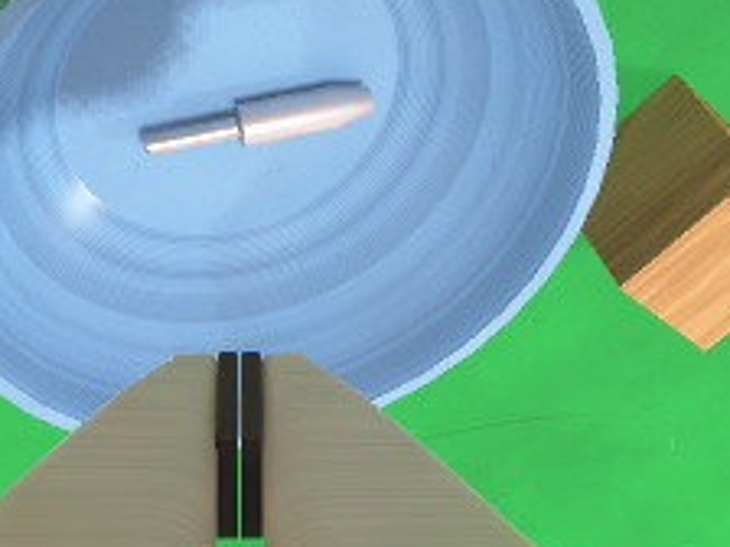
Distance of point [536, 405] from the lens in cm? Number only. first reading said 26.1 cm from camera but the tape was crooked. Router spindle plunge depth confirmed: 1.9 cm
36.4
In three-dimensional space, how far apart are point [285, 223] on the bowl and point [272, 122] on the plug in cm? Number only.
3.1
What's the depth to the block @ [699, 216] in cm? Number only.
28.6
